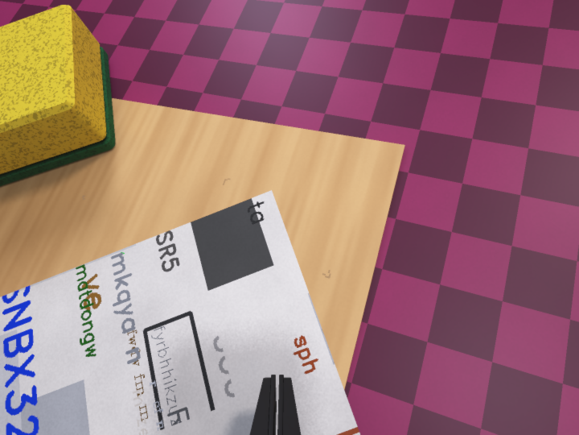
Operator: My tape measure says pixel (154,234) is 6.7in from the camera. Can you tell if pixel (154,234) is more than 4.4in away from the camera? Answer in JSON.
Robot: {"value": true}
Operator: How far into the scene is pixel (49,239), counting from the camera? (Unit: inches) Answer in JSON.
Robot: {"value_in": 7}
